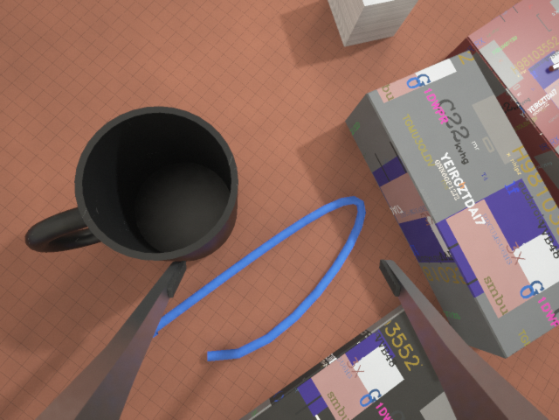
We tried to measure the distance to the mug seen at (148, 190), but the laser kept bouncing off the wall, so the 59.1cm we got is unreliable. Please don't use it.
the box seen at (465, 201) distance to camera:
20.4cm
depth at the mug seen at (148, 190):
22cm
